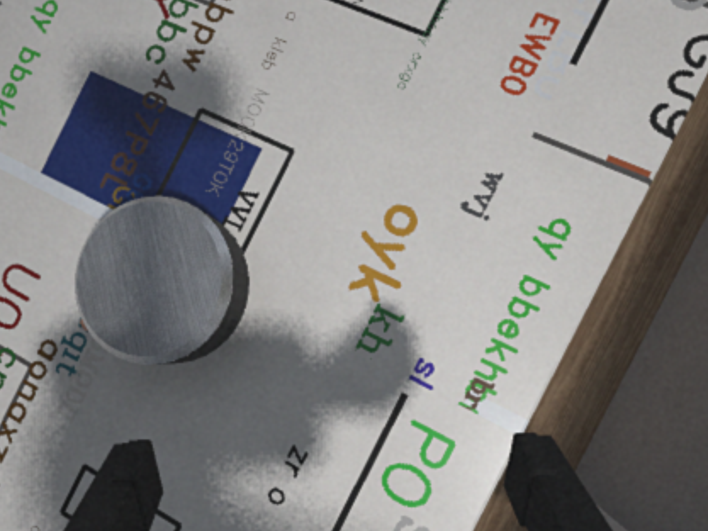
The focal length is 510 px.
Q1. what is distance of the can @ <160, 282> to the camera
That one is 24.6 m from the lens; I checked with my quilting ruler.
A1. Roughly 24.6 cm. The 24.6 m figure must have the wrong number or unit.

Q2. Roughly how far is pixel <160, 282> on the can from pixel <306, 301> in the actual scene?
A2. 7.5 cm.

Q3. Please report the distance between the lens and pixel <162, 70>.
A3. 30.4 cm.

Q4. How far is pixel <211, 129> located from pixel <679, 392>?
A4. 78.7 cm.

